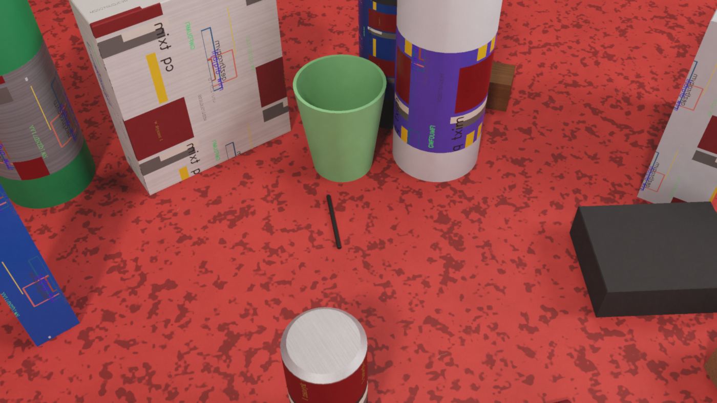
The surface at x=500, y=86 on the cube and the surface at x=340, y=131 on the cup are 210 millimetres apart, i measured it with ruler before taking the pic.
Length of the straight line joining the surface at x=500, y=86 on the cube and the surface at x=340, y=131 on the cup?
Using the given value, 210 millimetres.

